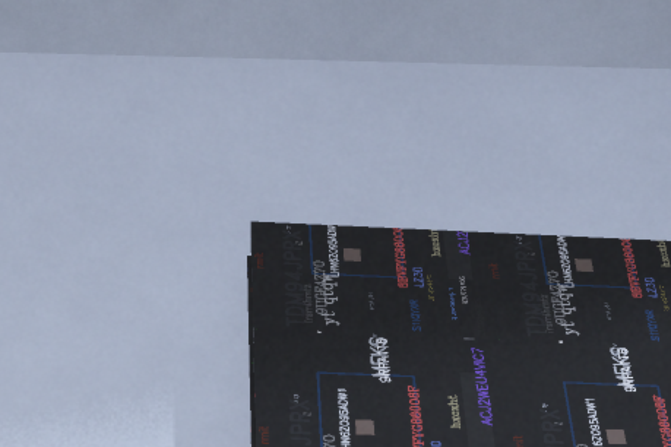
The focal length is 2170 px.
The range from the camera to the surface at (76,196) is 59cm.
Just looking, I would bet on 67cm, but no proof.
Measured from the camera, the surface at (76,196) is 59cm away.
